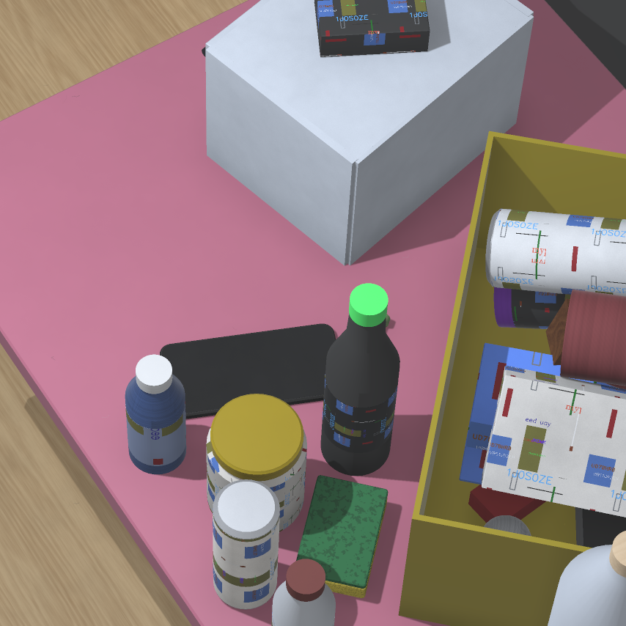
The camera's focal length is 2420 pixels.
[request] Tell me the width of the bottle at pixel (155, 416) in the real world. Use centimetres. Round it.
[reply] It measures about 5cm.
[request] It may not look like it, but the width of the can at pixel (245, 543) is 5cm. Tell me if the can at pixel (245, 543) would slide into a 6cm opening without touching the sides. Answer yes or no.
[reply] Yes.
